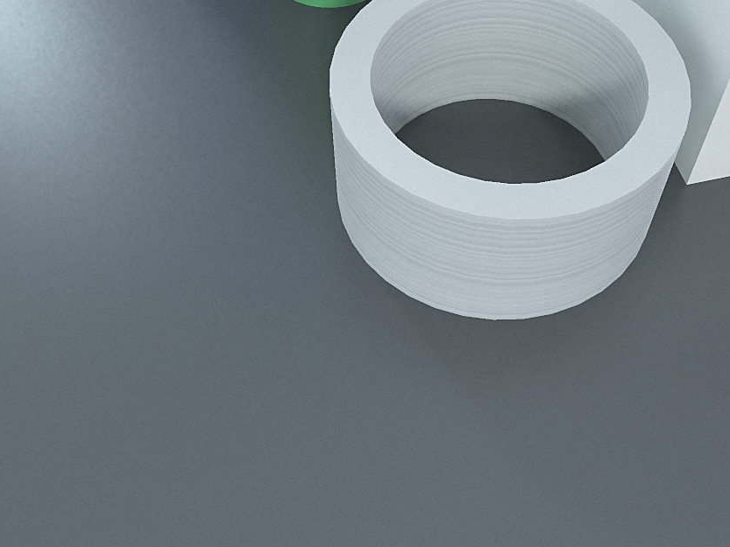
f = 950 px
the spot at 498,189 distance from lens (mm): 236
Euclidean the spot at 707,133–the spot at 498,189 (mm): 81
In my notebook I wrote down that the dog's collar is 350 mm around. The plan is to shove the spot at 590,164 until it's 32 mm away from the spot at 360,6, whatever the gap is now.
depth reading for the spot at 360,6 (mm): 346
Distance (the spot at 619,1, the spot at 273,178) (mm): 118
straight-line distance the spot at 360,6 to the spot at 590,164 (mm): 107
